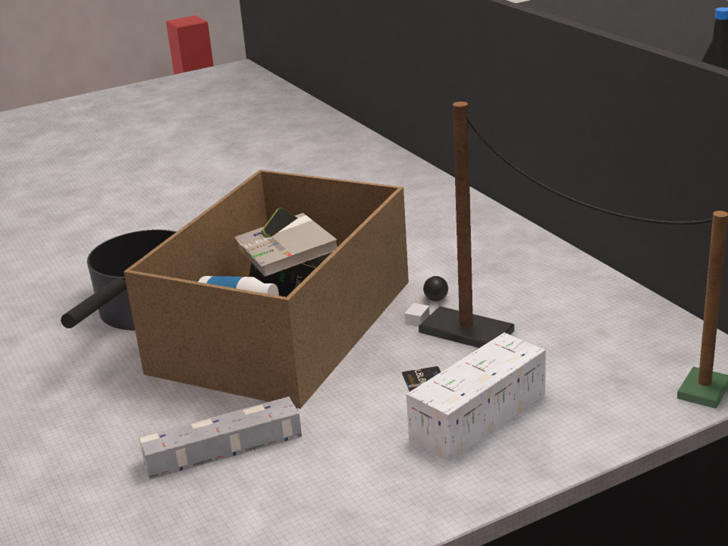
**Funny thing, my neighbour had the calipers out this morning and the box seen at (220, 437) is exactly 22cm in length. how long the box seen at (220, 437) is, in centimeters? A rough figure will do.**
22cm.

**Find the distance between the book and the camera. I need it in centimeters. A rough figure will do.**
It's 174cm away.

